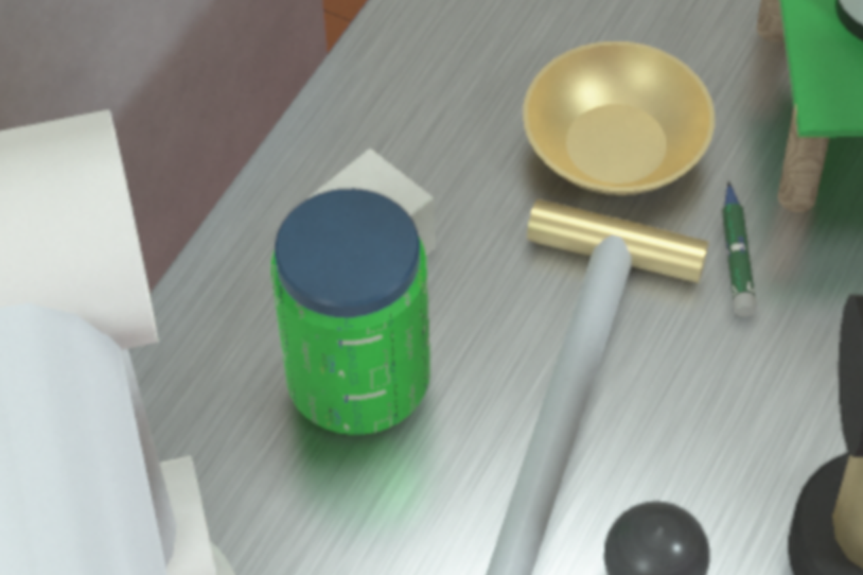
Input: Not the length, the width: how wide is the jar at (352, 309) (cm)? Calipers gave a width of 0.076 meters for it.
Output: 7.6
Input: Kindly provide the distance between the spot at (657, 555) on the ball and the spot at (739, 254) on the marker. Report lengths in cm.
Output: 21.6
